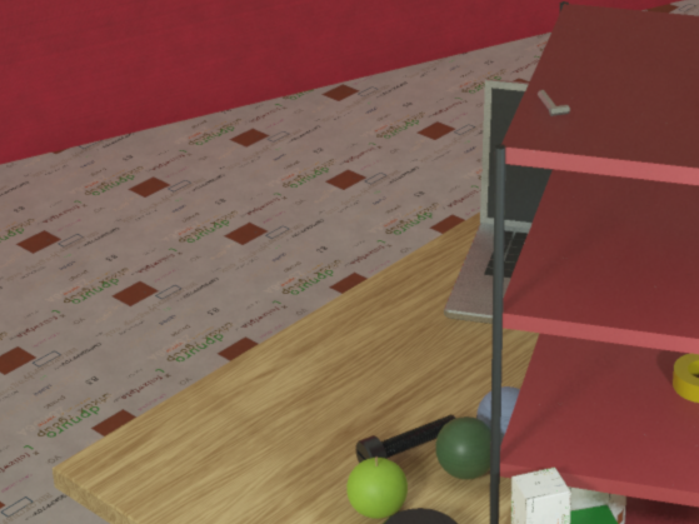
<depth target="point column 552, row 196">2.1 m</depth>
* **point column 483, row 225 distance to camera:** 2.8 m
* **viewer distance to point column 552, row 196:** 2.1 m
